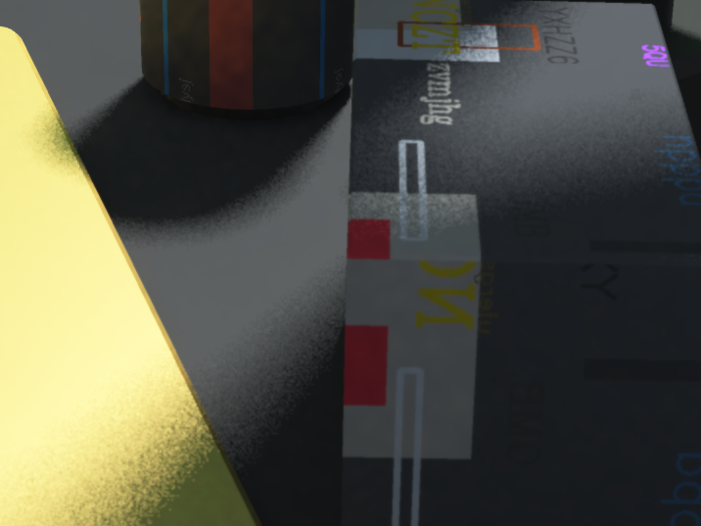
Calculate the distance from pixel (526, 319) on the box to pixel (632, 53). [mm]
Somewhere around 104 mm.

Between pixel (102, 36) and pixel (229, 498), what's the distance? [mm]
Estimated: 285 mm.

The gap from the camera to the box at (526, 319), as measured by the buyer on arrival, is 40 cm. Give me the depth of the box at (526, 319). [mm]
400 mm, going by the figure you gave.

